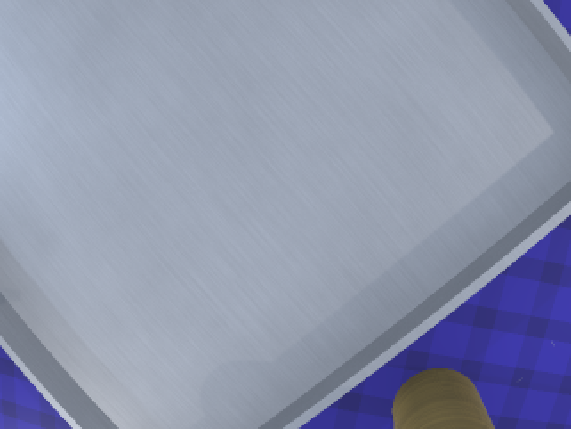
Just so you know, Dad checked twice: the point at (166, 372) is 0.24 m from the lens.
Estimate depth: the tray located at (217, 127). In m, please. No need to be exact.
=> approximately 0.22 m
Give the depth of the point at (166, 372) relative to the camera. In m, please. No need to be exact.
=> 0.24 m
